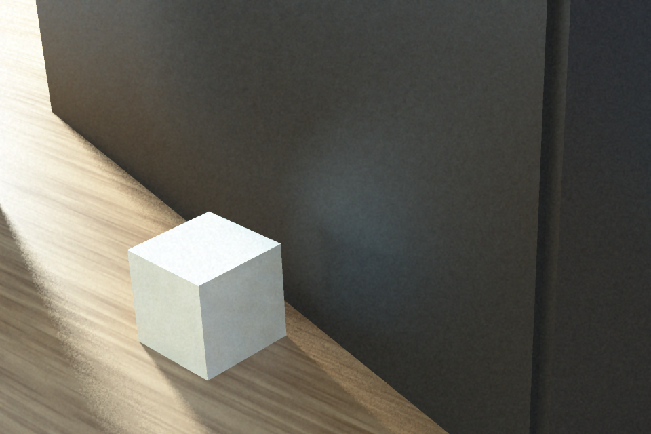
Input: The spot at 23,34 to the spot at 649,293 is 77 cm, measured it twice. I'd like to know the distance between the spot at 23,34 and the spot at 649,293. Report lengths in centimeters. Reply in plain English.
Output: The straight-line distance between the spot at 23,34 and the spot at 649,293 is 77 cm.
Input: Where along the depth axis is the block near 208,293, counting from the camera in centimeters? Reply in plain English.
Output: In camera coordinates, the block near 208,293 has a depth of 67 cm.
